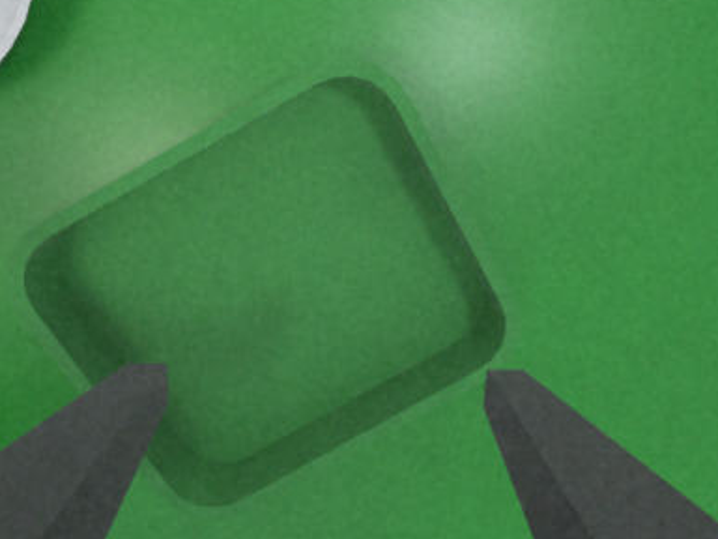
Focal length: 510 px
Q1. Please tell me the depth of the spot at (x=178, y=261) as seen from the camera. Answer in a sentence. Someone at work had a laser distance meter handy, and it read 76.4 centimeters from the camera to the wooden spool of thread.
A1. The depth is 21.9 centimeters.

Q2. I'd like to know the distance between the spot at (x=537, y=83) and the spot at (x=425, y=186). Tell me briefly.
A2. Straight line: 6.4 centimeters.

